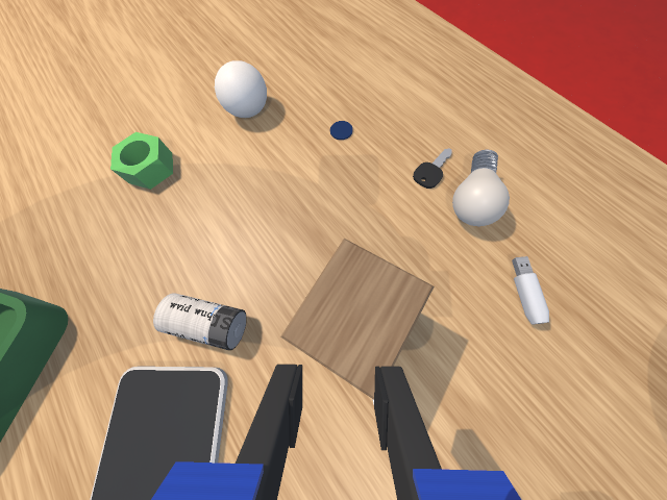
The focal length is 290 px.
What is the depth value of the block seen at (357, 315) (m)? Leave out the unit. 0.137
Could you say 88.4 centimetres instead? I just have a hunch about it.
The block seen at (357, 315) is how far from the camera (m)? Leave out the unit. 0.137
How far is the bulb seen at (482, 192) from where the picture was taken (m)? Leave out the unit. 0.186
